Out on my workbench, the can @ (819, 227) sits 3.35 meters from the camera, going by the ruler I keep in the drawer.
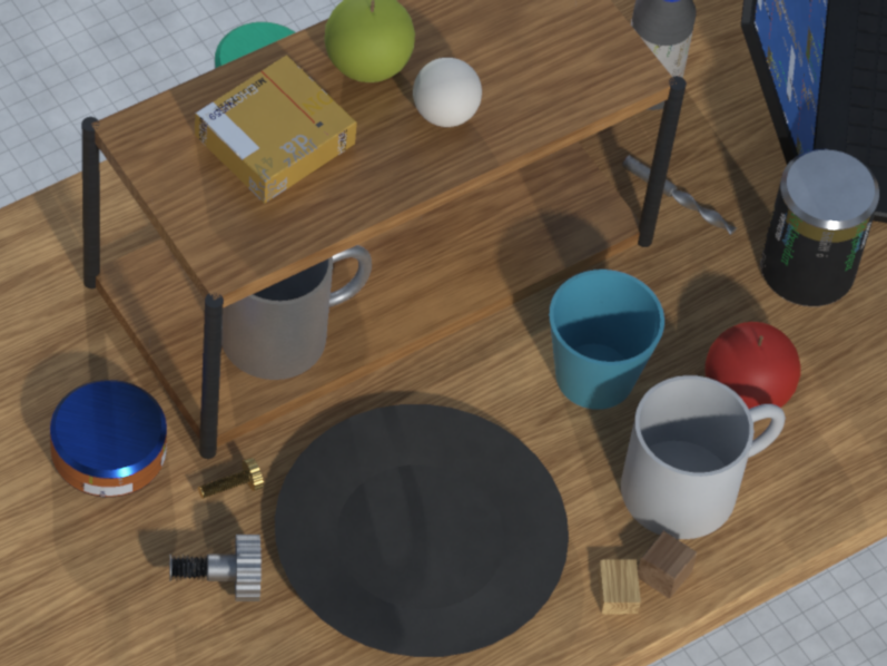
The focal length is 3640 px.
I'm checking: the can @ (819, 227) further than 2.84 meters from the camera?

Yes

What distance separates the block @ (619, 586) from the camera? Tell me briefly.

3.26 meters from the camera.

